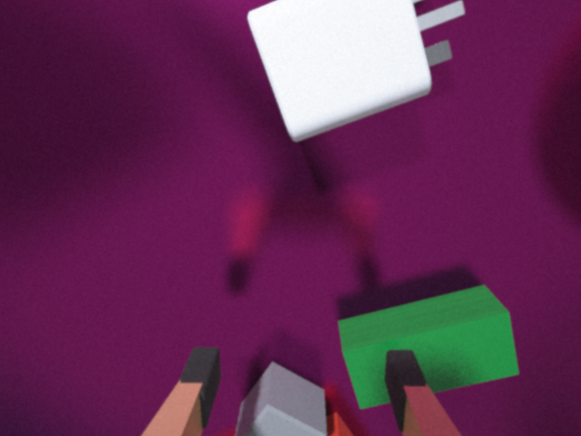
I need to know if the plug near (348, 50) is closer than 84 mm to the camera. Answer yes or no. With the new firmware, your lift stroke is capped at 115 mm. no
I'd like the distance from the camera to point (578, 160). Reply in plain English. Point (578, 160) sits about 163 mm away.
